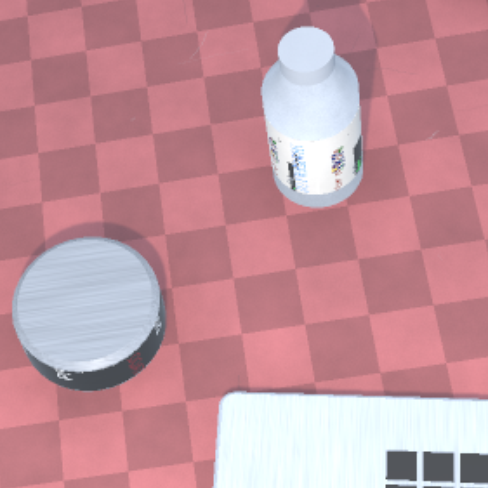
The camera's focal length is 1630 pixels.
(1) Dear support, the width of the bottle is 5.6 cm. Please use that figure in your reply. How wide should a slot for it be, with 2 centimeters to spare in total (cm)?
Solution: 7.6 centimeters
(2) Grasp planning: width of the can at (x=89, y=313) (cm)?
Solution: 8.7 centimeters
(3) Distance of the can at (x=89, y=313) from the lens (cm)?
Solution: 95.9 centimeters
